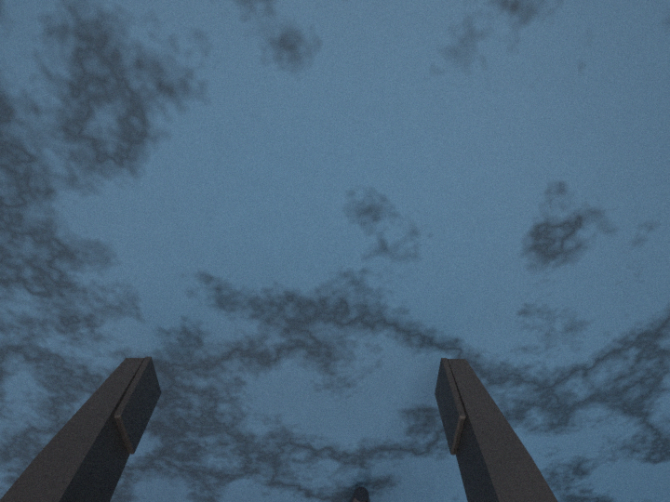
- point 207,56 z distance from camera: 9 centimetres
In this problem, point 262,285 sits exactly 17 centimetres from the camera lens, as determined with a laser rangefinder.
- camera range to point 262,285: 17 centimetres
